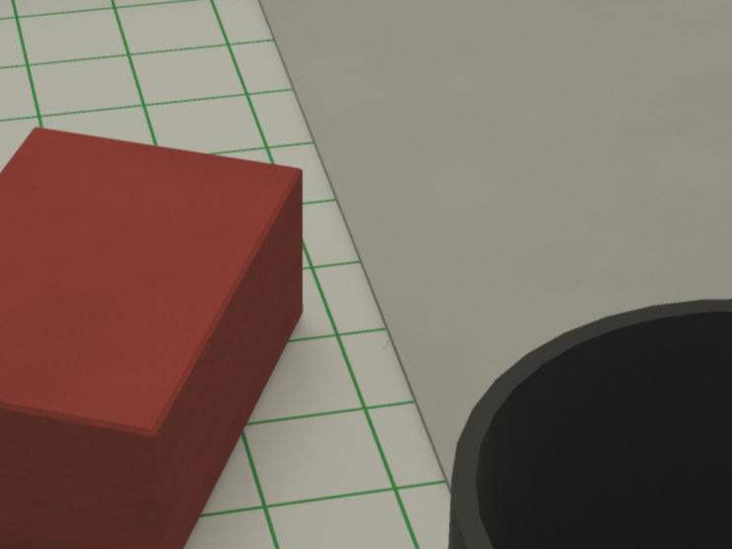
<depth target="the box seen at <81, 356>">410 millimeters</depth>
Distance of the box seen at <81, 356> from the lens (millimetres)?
410 millimeters
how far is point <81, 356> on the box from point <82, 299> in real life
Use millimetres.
18 millimeters
